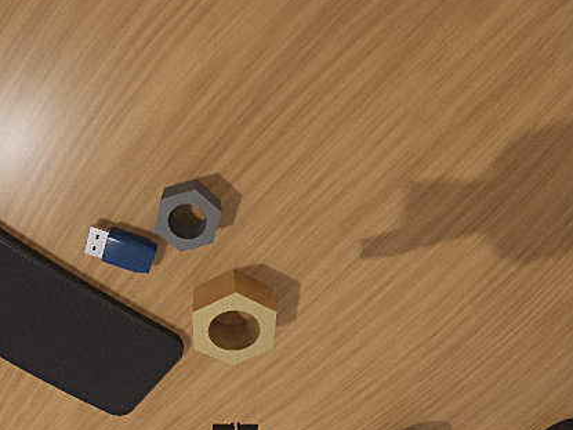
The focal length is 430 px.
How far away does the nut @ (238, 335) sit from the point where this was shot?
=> The camera is separated from the nut @ (238, 335) by 20.8 cm.
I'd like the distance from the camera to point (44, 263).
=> The camera is separated from point (44, 263) by 17.8 cm.
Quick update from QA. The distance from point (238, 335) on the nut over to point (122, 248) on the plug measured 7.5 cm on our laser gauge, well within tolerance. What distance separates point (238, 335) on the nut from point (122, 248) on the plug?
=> Taking depth into account, point (238, 335) on the nut and point (122, 248) on the plug are 7.5 cm apart.
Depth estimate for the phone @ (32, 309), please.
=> The phone @ (32, 309) is at a depth of 18.9 cm.
